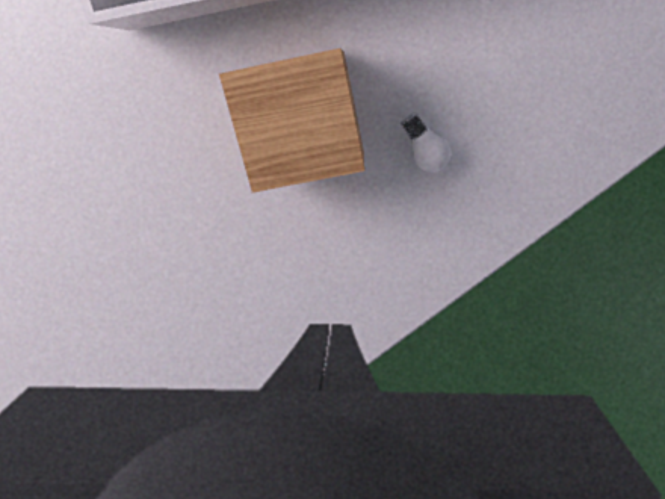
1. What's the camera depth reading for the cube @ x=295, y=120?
Maybe 23.9 centimetres.
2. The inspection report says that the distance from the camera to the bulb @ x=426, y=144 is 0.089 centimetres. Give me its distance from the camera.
I think there's been a mix-up: it looks like 27.7 centimetres, not 0.089 centimetres.
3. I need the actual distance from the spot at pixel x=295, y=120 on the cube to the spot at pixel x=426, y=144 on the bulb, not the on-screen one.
It's about 8.1 centimetres.
